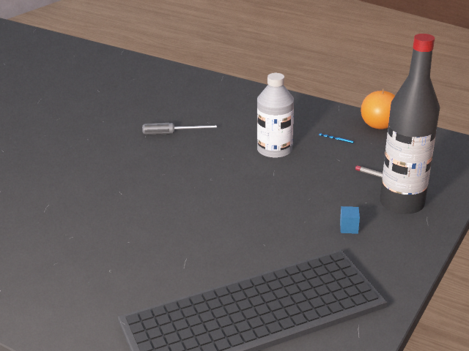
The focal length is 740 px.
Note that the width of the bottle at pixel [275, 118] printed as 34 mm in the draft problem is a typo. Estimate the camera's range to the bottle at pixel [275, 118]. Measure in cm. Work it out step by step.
Actual size: about 6.6 cm
Opposite edges: (257, 115), (293, 115)
Apparent size = 293 - 257 = 36 px
Depth = focal length * actual size / apparent size = 740 * 6.6 / 36 = 135.7 cm
